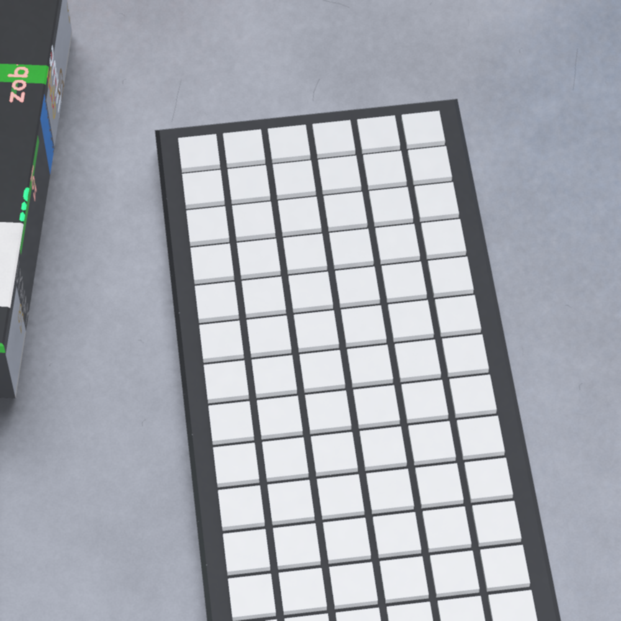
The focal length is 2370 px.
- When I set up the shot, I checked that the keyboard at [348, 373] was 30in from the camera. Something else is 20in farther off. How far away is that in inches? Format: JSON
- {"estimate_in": 50}
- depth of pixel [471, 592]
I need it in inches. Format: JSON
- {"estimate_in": 28.2}
